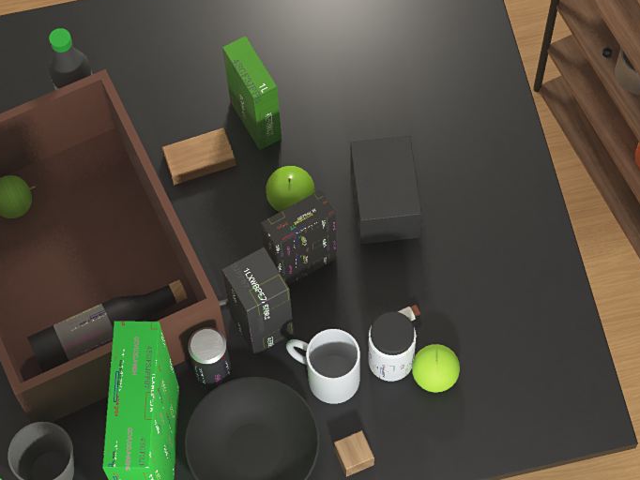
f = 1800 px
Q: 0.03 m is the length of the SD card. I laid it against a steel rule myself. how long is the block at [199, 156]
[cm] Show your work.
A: Depth ≈ 271.9 cm
Opposite edges: (168, 166), (230, 146)
Span in the image = √((230 - 168)² + (166 - 146)²) = 65 px
Physical span = depth · span in the image / focal length = 271.9 · 65 / 1800 = 9.8 cm
